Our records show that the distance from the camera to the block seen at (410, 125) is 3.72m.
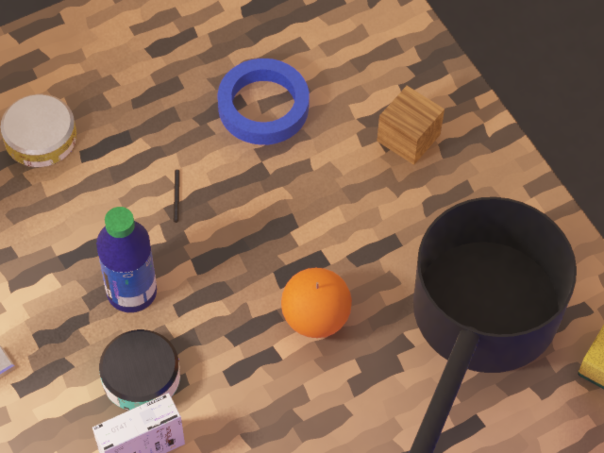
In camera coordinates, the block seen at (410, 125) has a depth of 3.72m.
